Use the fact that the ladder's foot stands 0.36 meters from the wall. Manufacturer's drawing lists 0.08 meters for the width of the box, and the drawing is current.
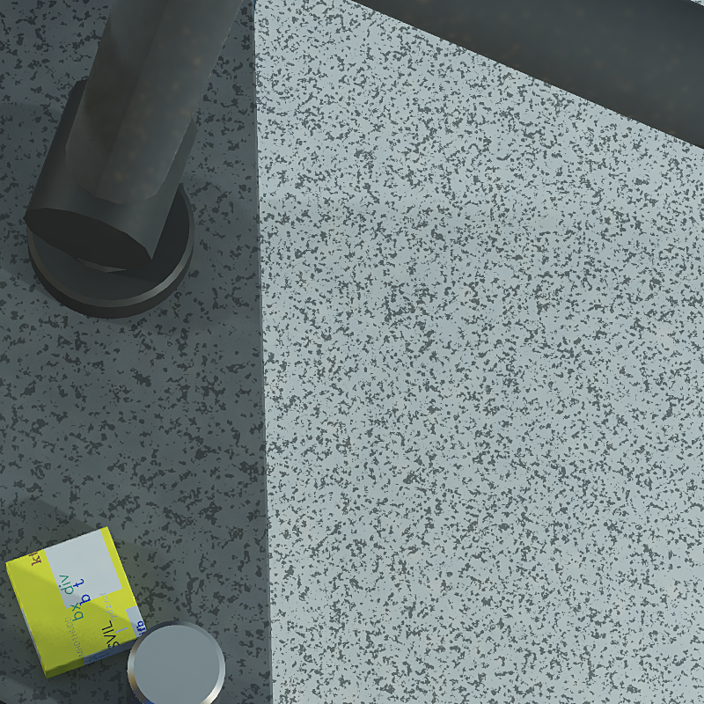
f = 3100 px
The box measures 0.08 meters across.
